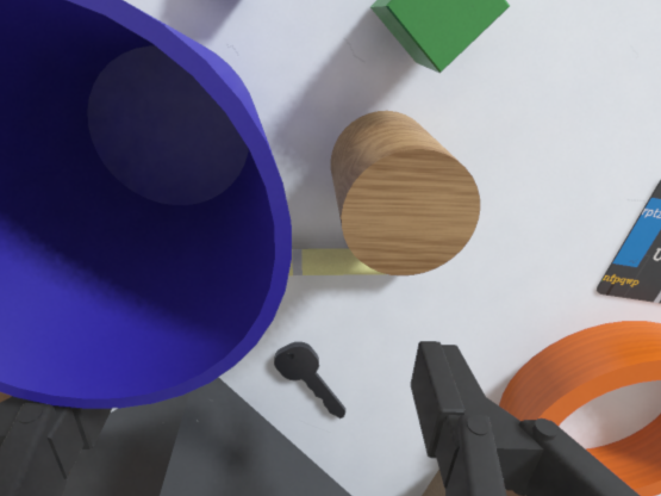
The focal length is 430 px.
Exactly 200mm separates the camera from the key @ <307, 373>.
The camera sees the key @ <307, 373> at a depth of 200mm.
